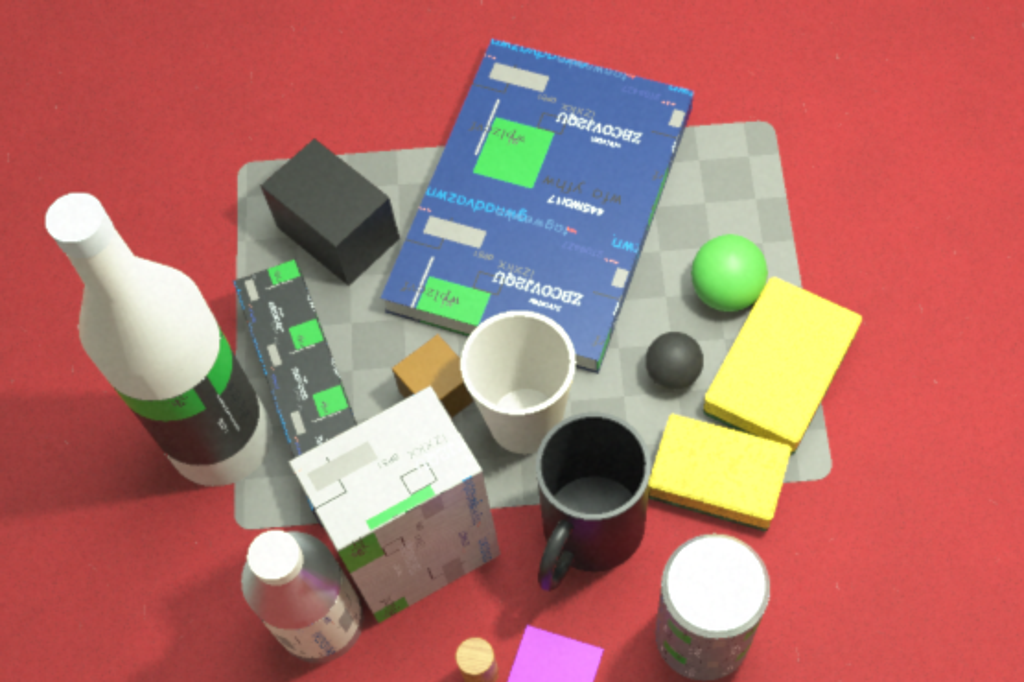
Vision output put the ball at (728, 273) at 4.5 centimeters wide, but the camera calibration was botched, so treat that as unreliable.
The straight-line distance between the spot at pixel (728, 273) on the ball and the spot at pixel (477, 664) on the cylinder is 33.4 centimeters.
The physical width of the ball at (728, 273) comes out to 5.5 centimeters.
